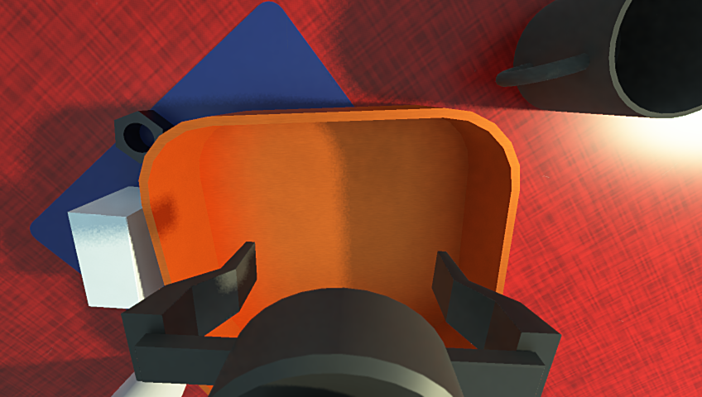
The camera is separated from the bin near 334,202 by 28.7 centimeters.
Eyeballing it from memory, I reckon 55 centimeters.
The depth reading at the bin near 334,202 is 28.7 centimeters.
